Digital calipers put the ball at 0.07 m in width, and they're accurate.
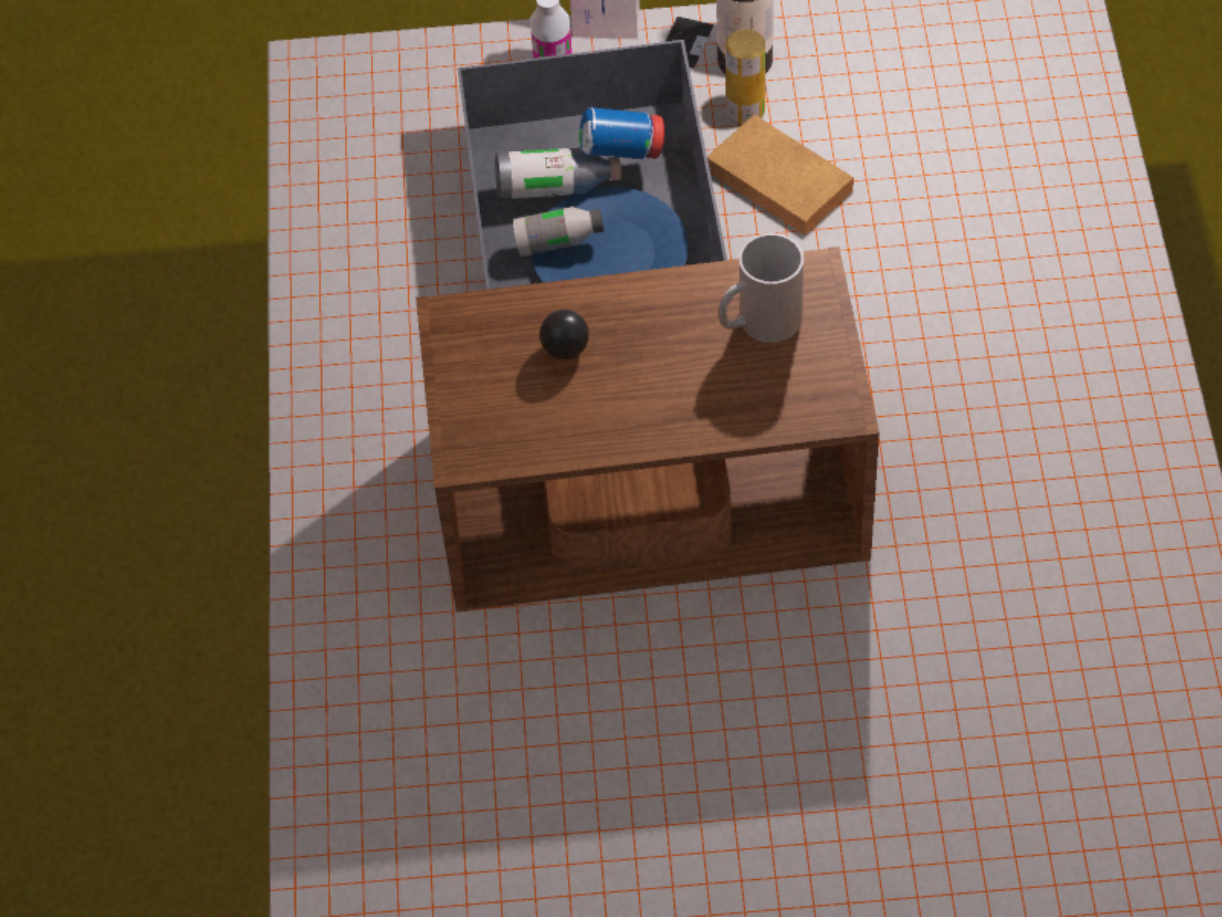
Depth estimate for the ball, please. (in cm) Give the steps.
Actual size = 7.0 cm (your figure)
Edge pixels: (539, 334), (588, 334)
Apparent size = 588 - 539 = 49 px
Focal length ~ 2680 px
Depth = focal length * actual size / apparent size = 2680 * 7.0 / 49 = 382.9 cm
